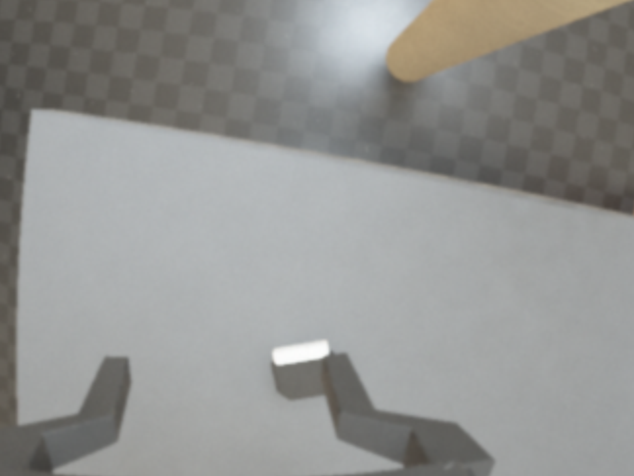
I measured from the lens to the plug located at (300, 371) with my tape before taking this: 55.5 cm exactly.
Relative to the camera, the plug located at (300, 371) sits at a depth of 55.5 cm.
